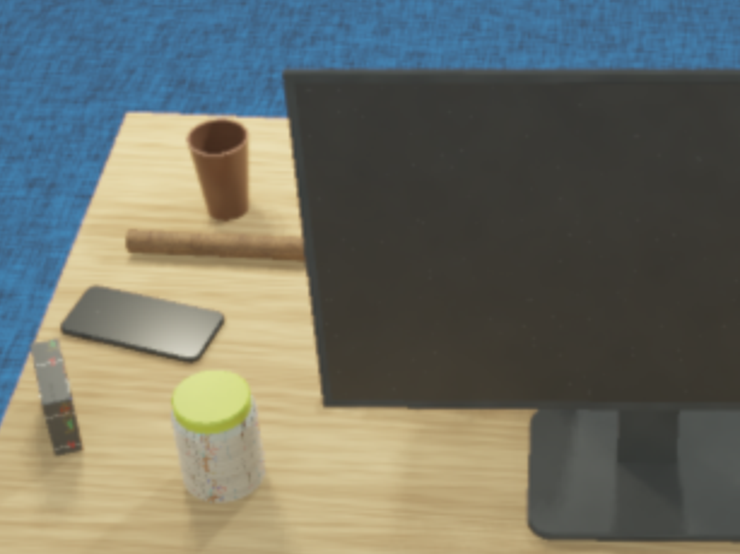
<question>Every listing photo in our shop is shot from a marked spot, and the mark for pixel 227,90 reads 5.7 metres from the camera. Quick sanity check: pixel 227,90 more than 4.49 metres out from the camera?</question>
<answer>yep</answer>
